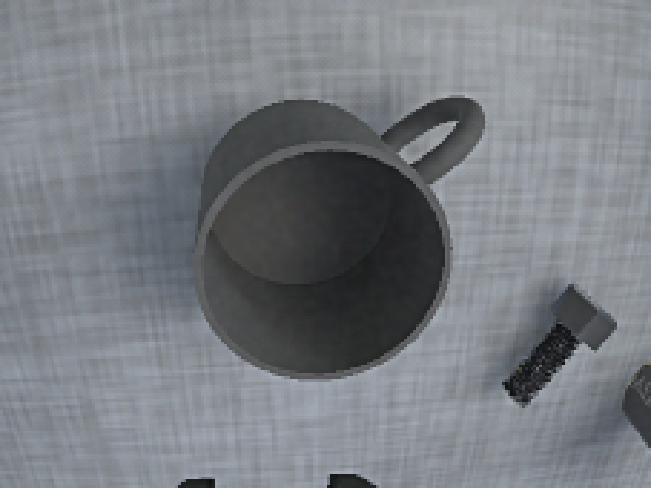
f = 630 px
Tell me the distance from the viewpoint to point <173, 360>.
30.8 cm or so.

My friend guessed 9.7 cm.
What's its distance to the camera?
It's roughly 30.8 cm from the lens.

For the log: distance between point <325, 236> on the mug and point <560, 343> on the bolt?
Around 13.8 cm, point to point.

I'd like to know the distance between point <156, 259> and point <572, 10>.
Approximately 23 cm.

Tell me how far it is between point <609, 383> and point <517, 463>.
About 7.8 cm apart.

